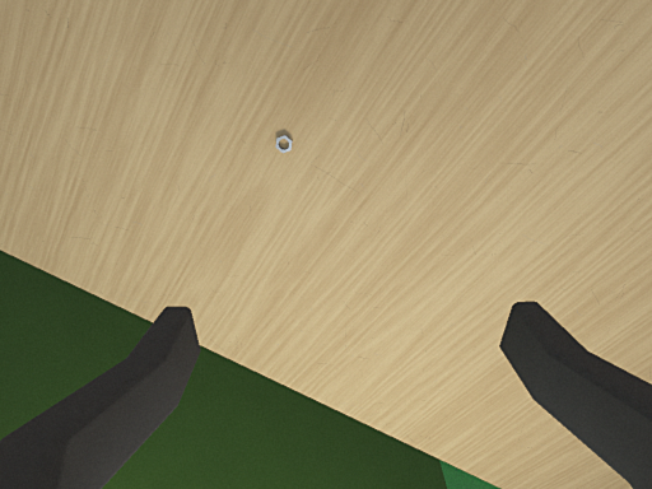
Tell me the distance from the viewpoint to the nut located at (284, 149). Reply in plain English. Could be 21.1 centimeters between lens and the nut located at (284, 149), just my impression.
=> Maybe 28.7 centimeters.
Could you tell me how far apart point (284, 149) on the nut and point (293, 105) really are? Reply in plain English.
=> My estimate is 3.6 centimeters.
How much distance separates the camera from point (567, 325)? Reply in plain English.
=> Roughly 37.6 centimeters from the viewpoint.
